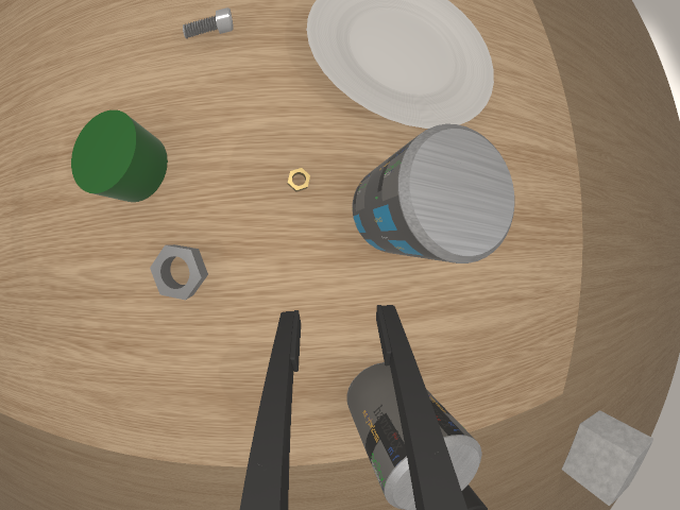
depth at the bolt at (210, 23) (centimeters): 18.7
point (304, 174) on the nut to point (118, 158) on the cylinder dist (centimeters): 14
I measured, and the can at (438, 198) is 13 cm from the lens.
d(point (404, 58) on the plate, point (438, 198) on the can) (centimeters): 18.8
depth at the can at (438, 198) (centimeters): 13
